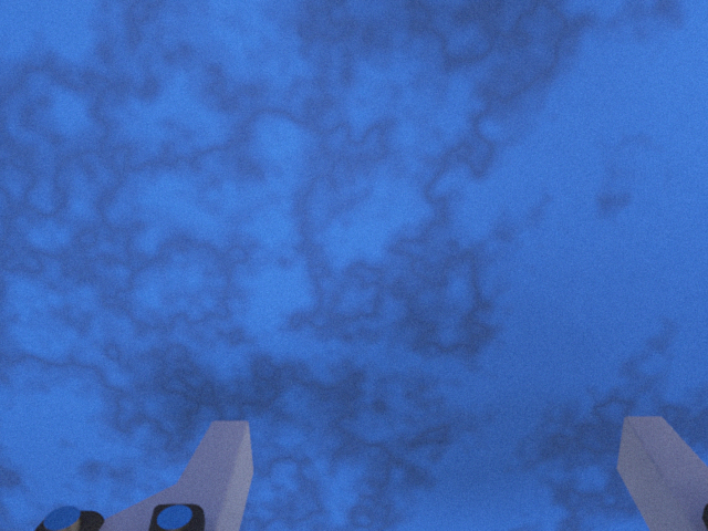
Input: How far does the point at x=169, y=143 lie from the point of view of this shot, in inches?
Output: About 4.5 inches
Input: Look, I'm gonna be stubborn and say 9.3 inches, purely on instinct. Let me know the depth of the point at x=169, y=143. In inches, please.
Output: About 4.5 inches
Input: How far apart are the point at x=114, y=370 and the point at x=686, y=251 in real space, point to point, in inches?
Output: About 4.3 inches
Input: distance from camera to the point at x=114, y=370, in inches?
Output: About 5.2 inches
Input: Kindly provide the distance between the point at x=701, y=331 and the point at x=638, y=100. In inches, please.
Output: About 1.8 inches
